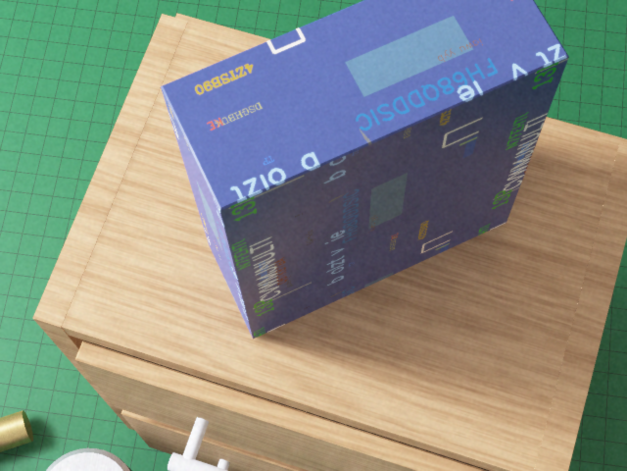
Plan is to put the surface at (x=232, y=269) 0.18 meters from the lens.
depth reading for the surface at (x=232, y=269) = 0.556 meters
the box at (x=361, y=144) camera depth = 0.479 meters
